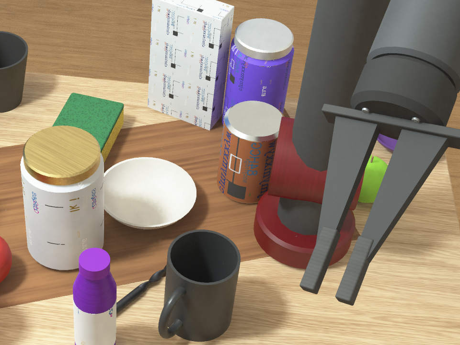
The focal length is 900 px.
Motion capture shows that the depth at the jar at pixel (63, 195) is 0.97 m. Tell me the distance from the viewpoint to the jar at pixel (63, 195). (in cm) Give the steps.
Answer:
Distance ~ 97.0 cm (from the question)
No estimate is needed, so the answer is 97.0 cm.
